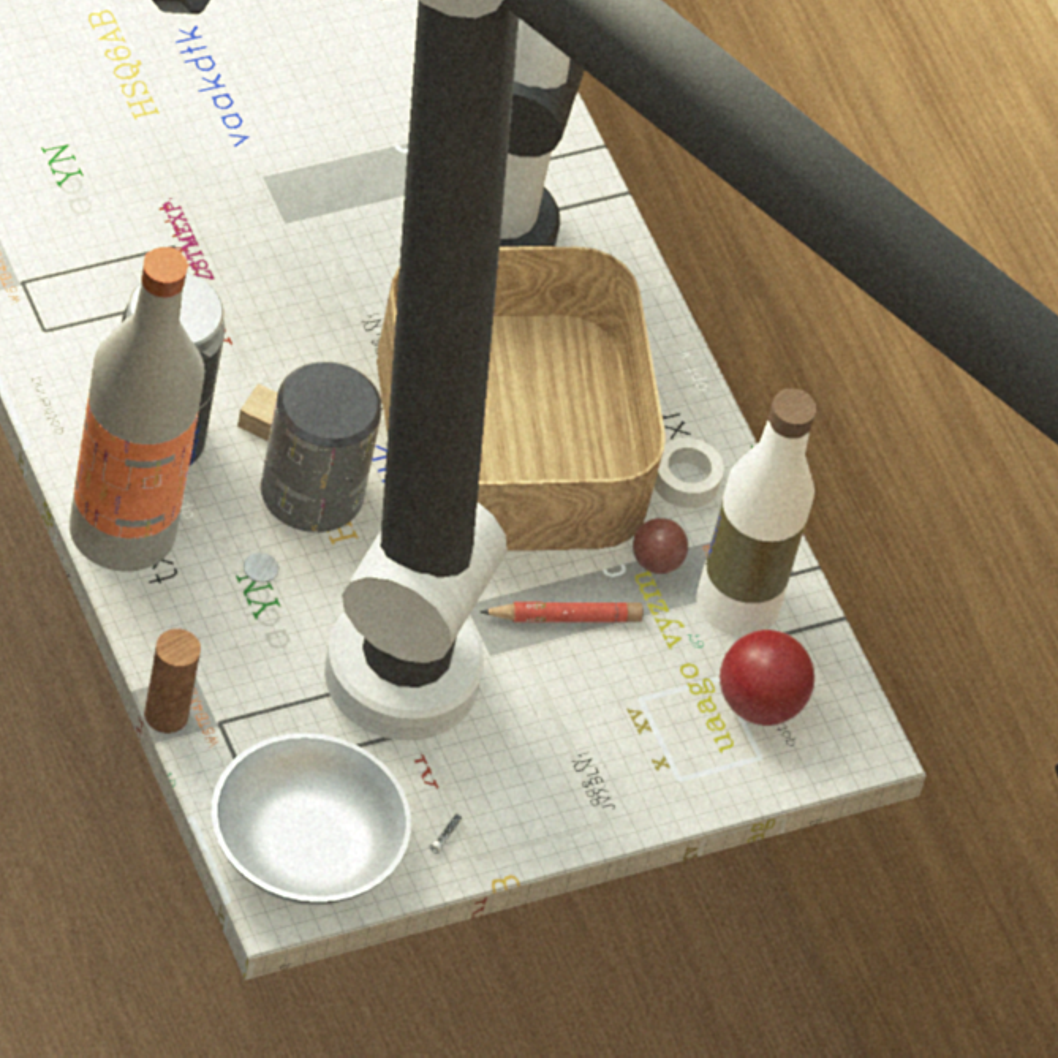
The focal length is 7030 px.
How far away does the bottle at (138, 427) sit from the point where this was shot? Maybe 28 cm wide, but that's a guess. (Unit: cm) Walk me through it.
True size ≈ 7.5 cm
Endpoints: (88, 399), (197, 418)
Size in the image = sqrt((197 - 88)^2 + (418 - 399)^2) = 111 px
Depth = focal length * true size / size in the image = 7030 * 7.5 / 111 = 475.0 cm
